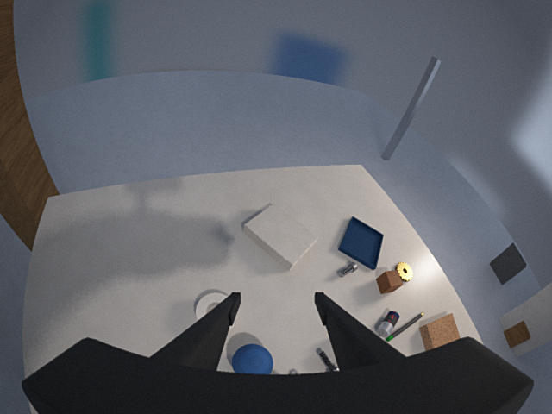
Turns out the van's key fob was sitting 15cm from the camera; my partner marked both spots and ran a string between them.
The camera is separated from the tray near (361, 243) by 48cm.
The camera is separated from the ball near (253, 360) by 23cm.
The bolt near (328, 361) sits 28cm from the camera.
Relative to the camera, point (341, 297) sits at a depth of 38cm.
